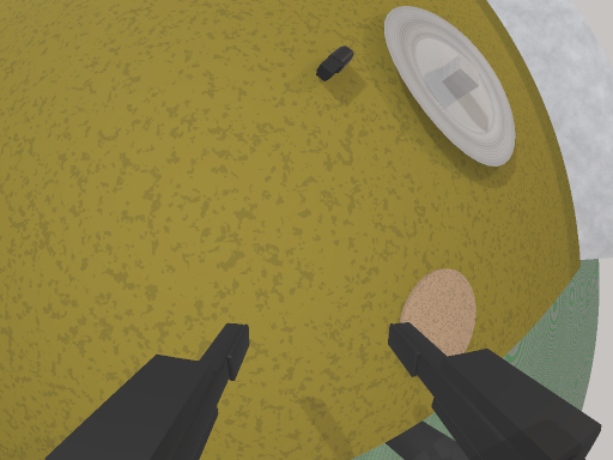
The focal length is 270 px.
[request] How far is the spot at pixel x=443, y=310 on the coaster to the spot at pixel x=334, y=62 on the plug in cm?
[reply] The distance is about 23.8cm.
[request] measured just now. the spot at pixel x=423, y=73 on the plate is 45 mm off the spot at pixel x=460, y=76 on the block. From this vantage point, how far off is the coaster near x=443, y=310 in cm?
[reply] 21.8cm from the camera.
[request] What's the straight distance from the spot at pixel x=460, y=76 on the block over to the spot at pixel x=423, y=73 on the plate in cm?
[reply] Straight line: 4.5cm.
